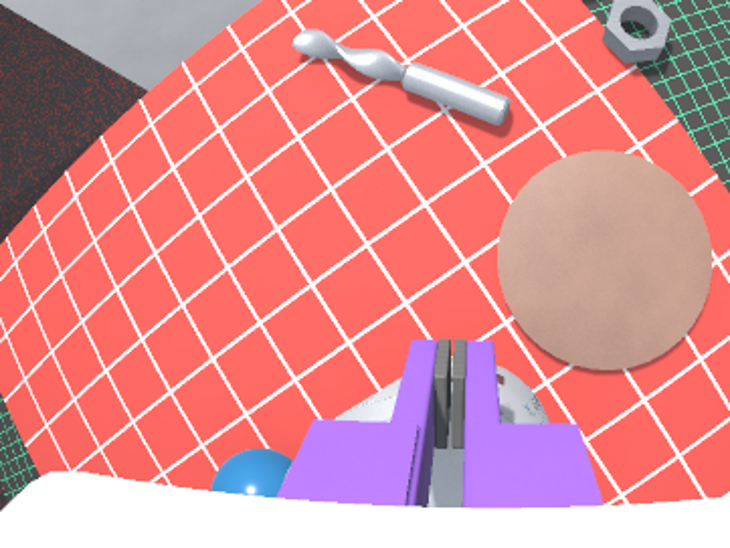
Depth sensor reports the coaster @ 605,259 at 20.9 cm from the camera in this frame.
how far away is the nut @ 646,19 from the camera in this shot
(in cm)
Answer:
20.8 cm
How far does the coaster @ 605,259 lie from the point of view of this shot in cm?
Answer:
20.9 cm
